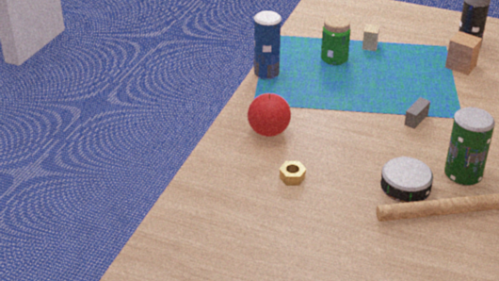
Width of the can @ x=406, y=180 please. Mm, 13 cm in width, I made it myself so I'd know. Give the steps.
Actual size ~ 13.0 cm (as stated)
Answer: 13.0 cm
